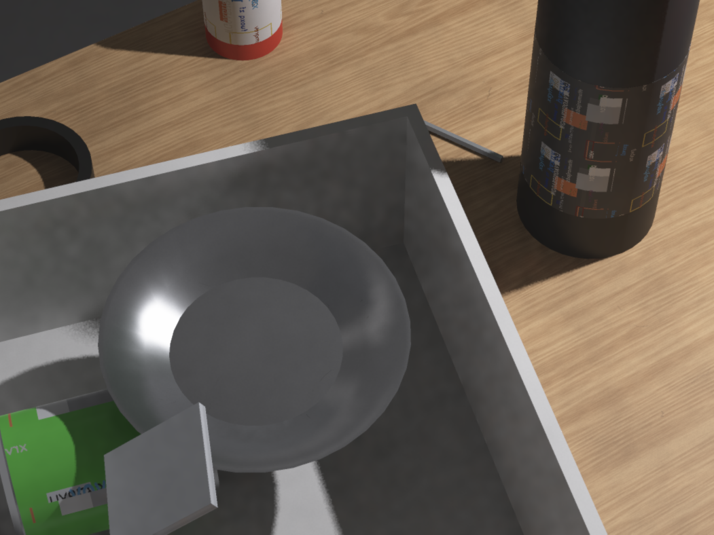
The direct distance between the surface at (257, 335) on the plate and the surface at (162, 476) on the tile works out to 11.2 centimeters.
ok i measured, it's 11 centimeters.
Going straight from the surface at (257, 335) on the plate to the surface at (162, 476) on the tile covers 11 centimeters.
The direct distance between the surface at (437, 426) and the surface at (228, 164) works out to 19 centimeters.
